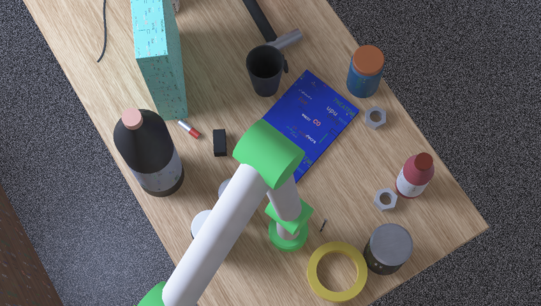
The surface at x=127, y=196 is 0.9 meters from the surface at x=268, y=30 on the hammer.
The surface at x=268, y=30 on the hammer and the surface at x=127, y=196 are 0.9 meters apart.
